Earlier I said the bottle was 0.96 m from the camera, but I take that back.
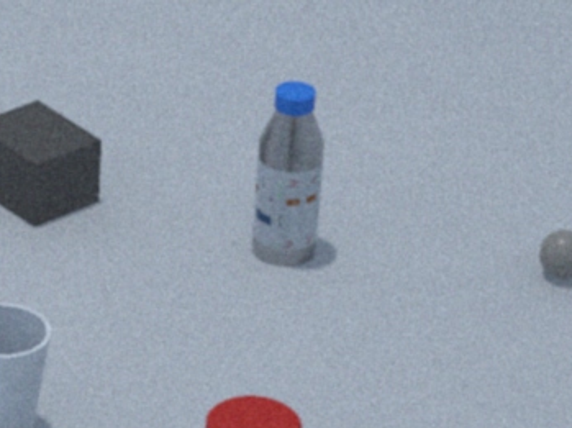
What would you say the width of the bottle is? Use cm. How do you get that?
Distance from the camera ≈ 274.8 cm
Opposite edges: (258, 171), (320, 176)
Span in the image = sqrt((320 - 258)^2 + (176 - 171)^2) = 62 px
Focal length ≈ 3700 px
Actual span = distance from the camera * span in the image / focal length = 274.8 * 62 / 3700 = 4.6 cm
